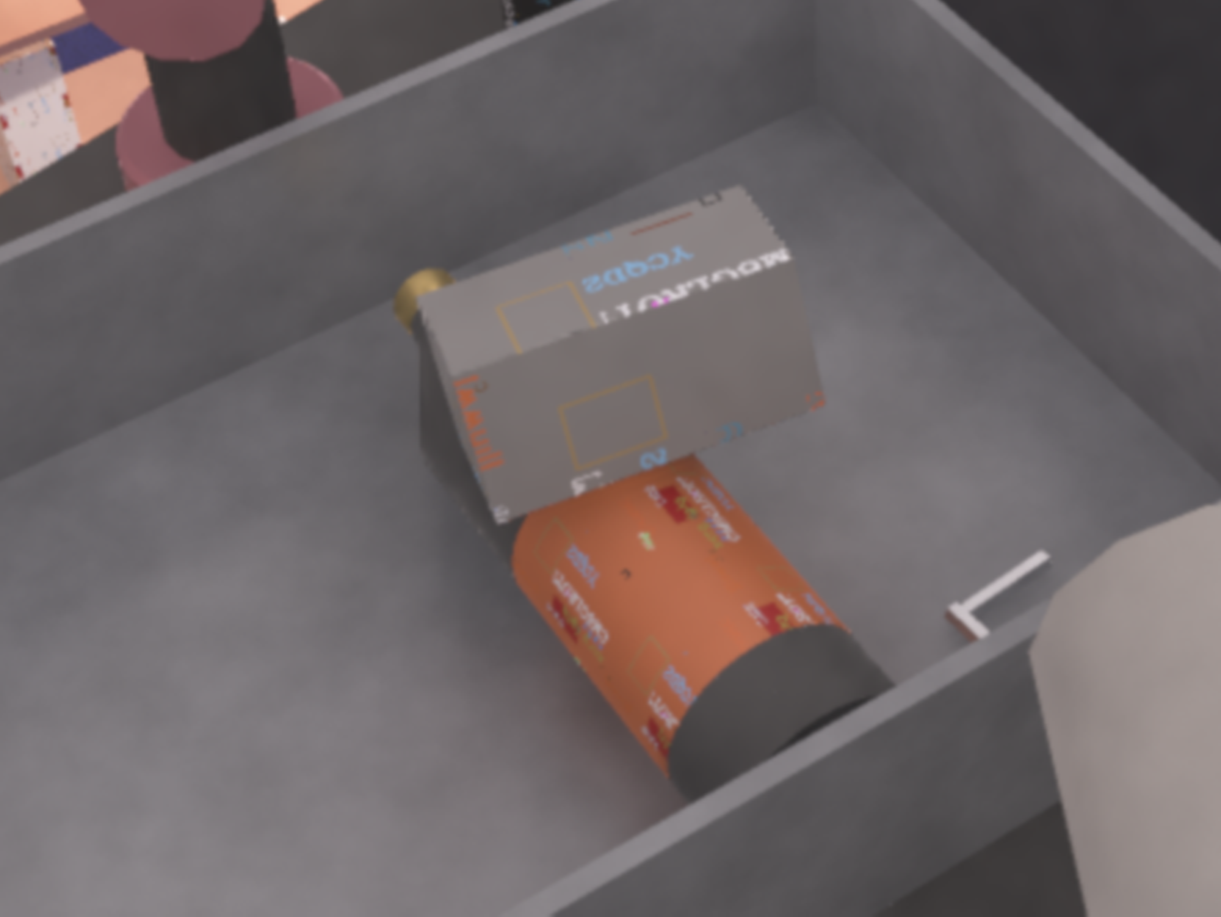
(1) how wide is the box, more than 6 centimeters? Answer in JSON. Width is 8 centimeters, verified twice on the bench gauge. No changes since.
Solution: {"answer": true}
